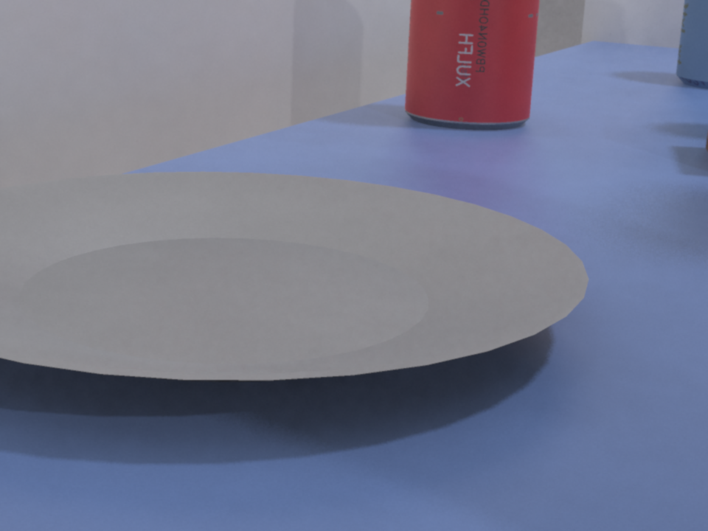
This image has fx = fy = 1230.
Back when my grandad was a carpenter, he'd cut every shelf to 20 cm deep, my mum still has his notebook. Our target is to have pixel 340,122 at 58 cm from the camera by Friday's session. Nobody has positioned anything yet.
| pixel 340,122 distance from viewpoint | 71 cm. |
